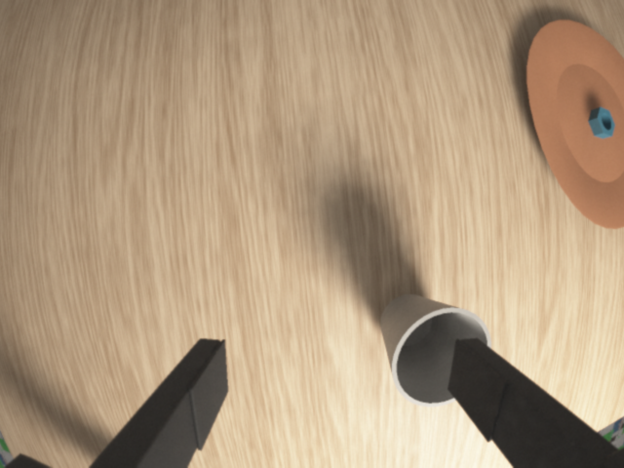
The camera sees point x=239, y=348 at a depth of 11.3 in.
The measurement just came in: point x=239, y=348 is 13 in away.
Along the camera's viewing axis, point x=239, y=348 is 13 in out.
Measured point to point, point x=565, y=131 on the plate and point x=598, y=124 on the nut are 2.3 in apart.
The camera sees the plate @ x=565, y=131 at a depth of 12.5 in.
